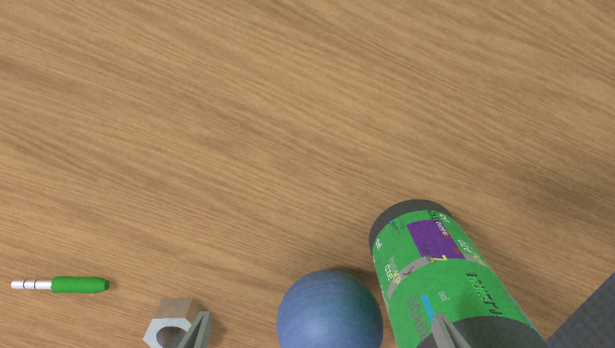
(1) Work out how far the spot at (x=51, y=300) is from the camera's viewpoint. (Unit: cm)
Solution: Approx. 26.7 centimetres
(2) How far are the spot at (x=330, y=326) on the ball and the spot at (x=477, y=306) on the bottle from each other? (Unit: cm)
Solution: Approx. 8.2 centimetres
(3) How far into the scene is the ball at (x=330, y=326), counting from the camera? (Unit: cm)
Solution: Approx. 20.4 centimetres
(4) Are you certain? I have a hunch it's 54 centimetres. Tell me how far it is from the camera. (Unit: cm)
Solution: Approx. 20.4 centimetres
